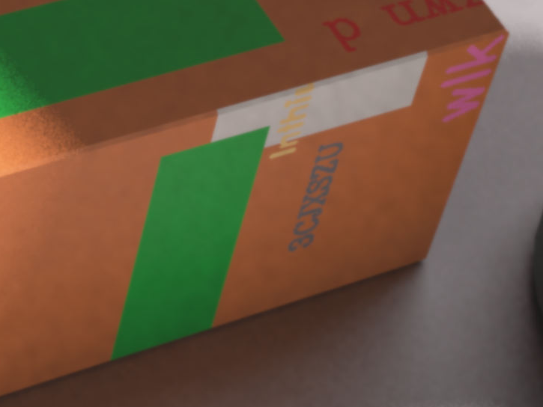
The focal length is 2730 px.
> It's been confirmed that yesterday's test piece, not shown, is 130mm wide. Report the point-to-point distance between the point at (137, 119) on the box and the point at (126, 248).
Close to 35mm.
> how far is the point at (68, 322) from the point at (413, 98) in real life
They're about 83mm apart.
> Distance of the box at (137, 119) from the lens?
I'd say 516mm.
